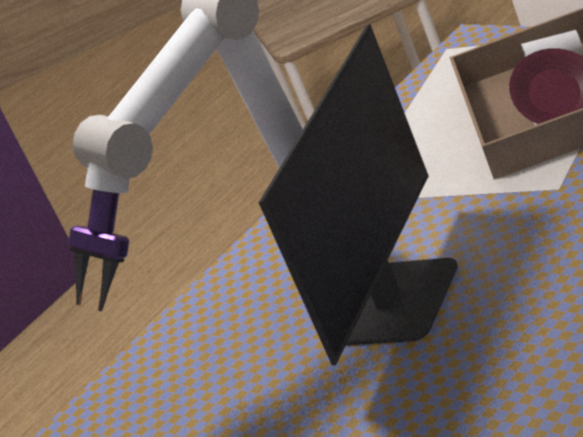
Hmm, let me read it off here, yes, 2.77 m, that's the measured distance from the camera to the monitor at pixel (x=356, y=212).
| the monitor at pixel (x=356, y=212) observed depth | 2.77 m |
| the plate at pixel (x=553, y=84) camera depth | 3.2 m |
